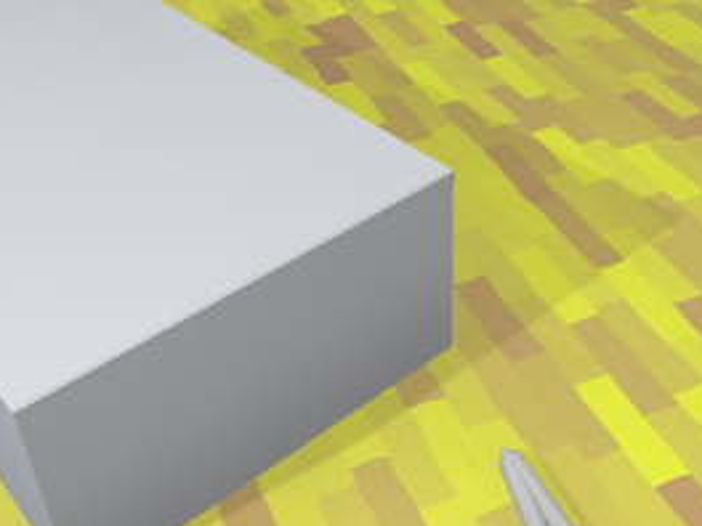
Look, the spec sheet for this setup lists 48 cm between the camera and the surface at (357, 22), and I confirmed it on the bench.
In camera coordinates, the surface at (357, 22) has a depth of 48 cm.
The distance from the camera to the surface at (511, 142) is 39 cm.
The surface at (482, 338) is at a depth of 31 cm.
